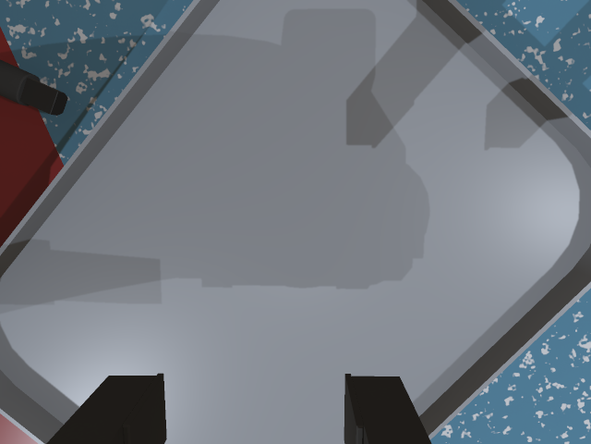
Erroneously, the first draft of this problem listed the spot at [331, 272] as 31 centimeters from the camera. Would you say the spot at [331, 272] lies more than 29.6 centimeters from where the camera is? no
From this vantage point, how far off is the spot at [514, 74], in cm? Somewhere near 19.5 centimeters.
